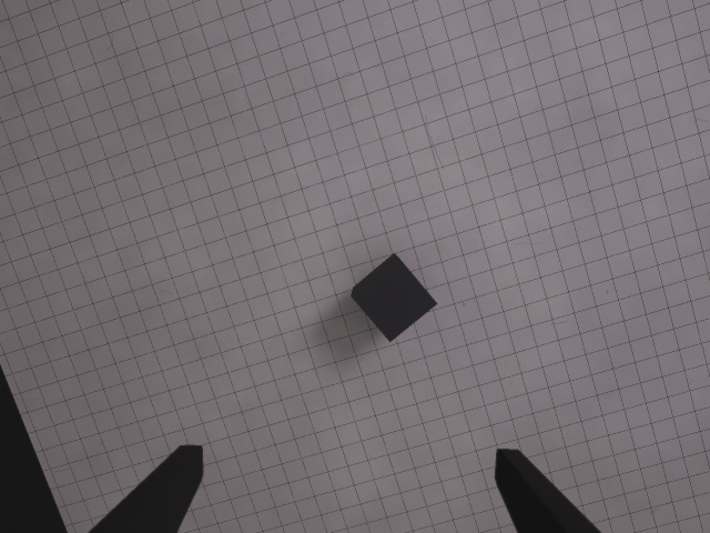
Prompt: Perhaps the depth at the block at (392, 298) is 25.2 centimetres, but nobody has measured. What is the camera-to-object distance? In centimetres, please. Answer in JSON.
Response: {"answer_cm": 18.3}

